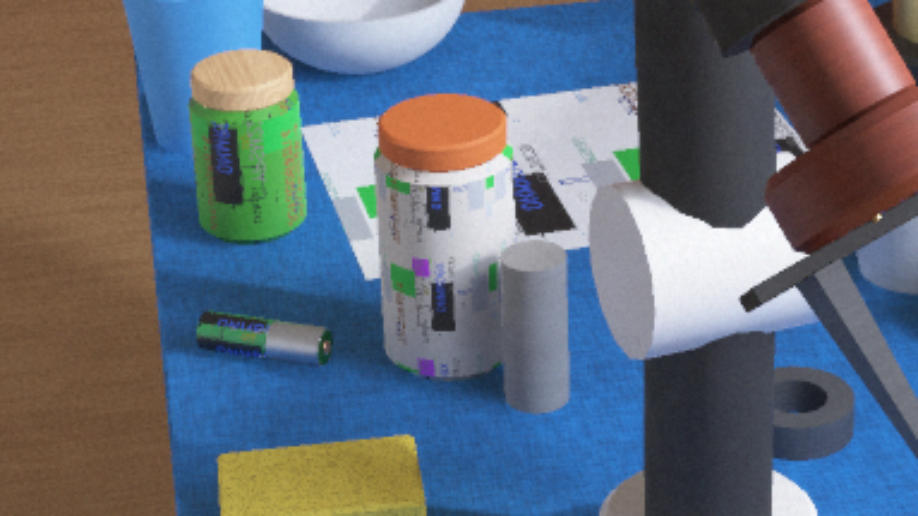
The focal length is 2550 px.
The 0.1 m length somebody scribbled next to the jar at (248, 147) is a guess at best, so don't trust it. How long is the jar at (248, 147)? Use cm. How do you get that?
Distance from the camera ≈ 146.5 cm
Opposite edges: (240, 50), (254, 244)
Apparent size = sqrt((254 - 240)^2 + (244 - 50)^2) = 195 px
Real size = distance from the camera * apparent size / focal length = 146.5 * 195 / 2550 = 11.2 cm
